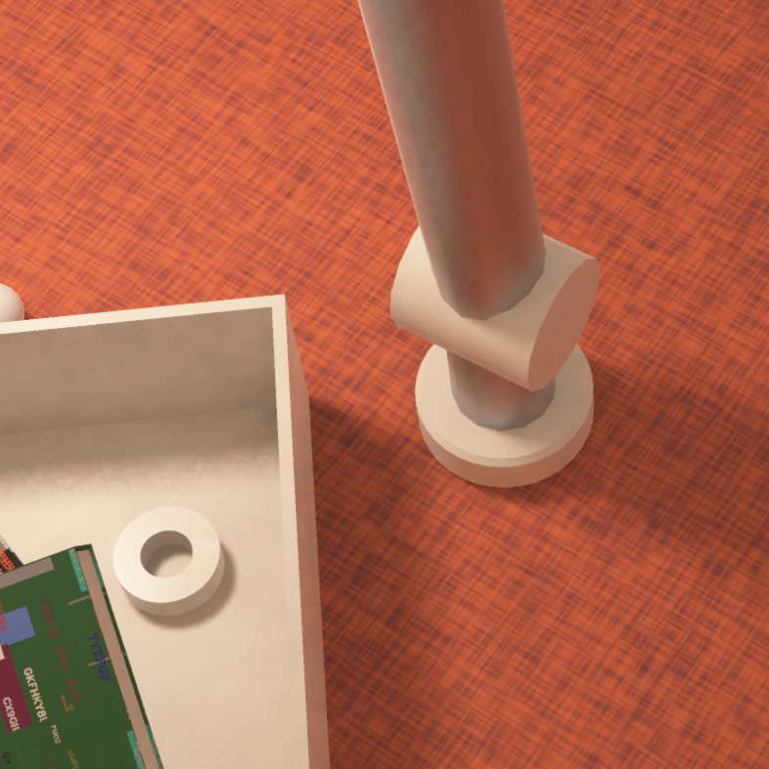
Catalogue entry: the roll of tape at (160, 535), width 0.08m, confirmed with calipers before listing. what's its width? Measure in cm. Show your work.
Actual size = 8.0 cm (your figure)
No estimate is needed, so the answer is 8.0 cm.
